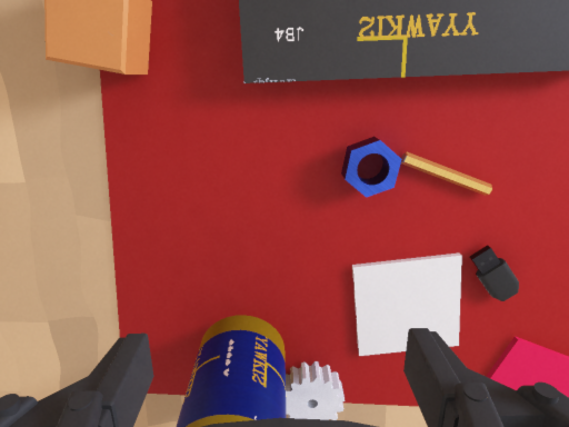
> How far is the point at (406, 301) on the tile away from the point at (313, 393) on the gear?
80 mm
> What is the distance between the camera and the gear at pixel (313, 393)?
242 mm
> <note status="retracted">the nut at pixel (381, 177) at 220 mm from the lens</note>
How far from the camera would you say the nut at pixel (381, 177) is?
204 mm
